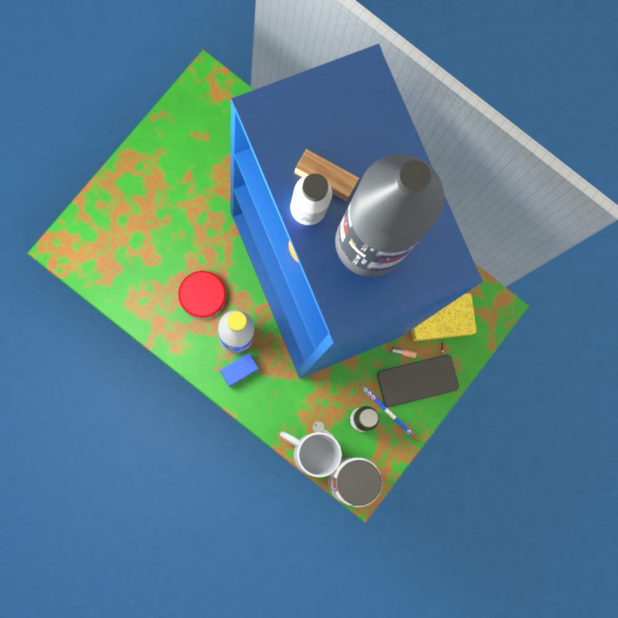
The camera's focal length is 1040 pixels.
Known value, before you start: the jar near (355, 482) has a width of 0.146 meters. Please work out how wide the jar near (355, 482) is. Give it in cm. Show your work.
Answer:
Actual size ≈ 14.6 cm (from the question)
Answer: 14.6 cm
